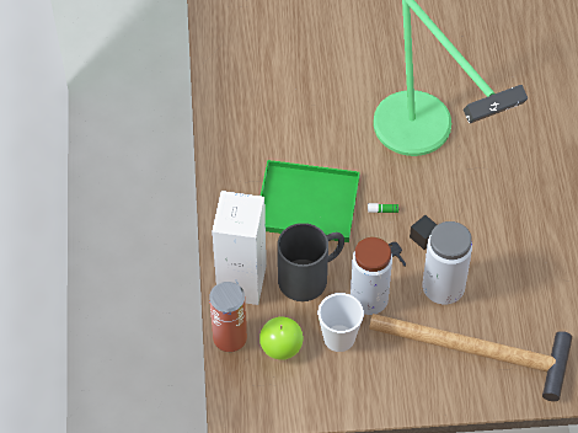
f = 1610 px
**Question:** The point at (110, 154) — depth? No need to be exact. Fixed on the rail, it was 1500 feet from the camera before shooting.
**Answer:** I think there's been a mix-up: it looks like 13 feet, not 1500 feet.

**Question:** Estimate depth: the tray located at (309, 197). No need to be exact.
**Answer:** 9 feet

